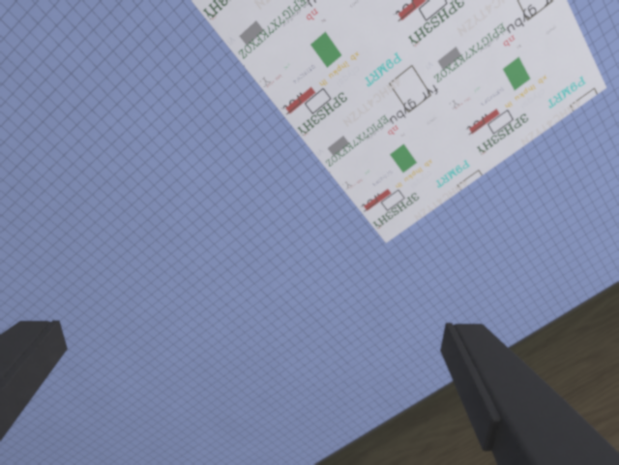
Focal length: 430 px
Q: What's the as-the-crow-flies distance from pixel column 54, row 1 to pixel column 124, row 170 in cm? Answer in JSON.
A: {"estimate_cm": 12.2}
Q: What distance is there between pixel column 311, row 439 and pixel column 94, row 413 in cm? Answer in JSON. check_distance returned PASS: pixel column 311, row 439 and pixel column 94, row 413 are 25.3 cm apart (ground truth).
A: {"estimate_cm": 25.3}
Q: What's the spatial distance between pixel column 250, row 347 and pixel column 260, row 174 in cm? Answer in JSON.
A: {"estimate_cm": 19.1}
